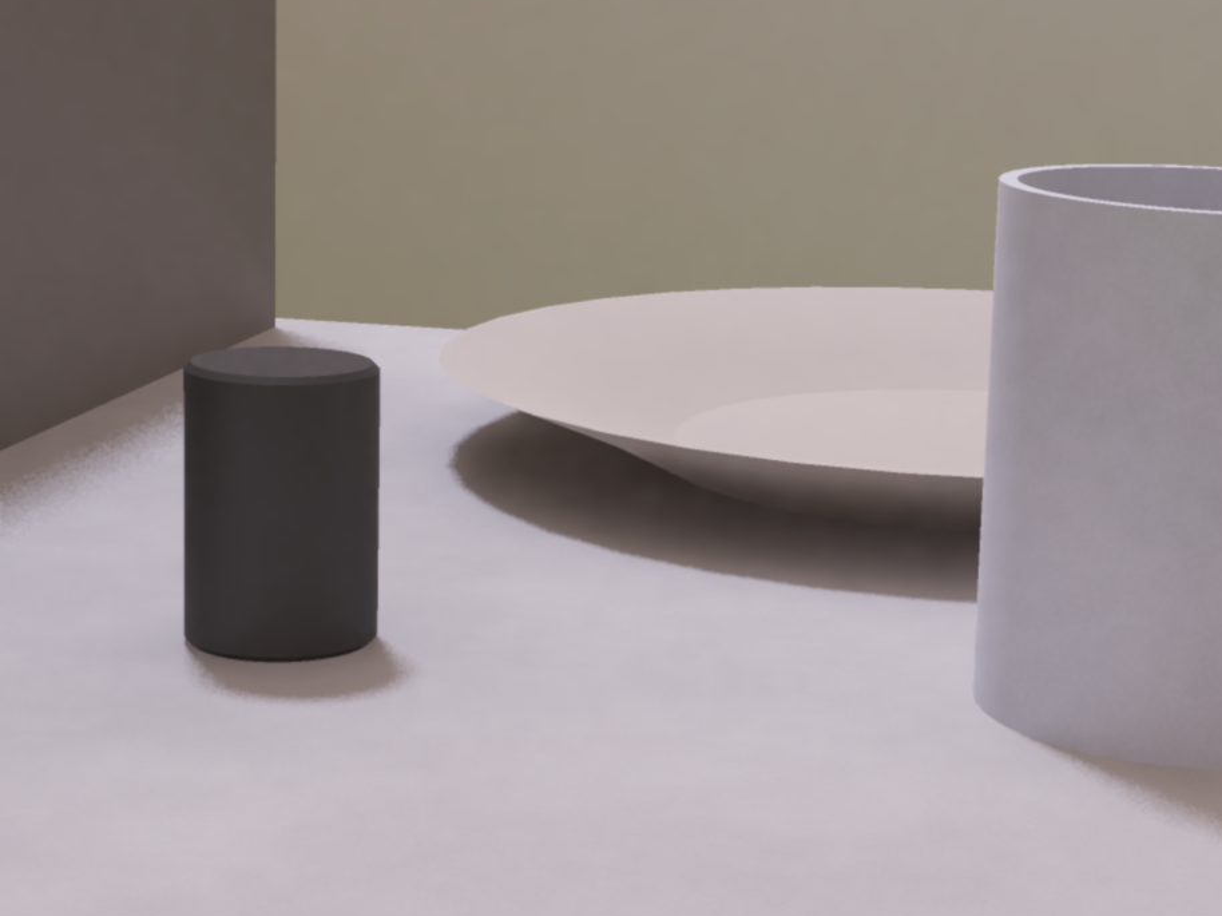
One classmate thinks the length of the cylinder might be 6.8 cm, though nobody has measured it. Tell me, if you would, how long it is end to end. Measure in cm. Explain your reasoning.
Distance: about 50.4 cm
Edge pixels: (282, 347), (282, 661)
Span in pixels = 661 - 347 = 314 px
Focal length: about 2900 px
True span = distance * span in pixels / focal length = 50.4 * 314 / 2900 = 5.5 cm
